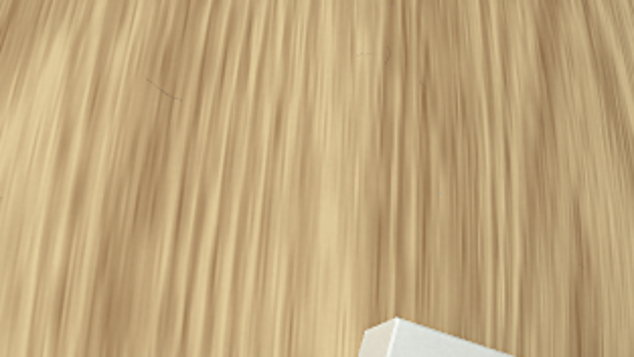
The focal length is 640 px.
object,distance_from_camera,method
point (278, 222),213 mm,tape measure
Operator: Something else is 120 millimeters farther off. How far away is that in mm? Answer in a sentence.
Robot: That comes to 333 millimeters.
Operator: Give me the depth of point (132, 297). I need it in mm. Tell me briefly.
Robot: Depth: 193 millimeters.
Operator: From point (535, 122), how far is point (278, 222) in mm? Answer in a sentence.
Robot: I get 117 millimeters.
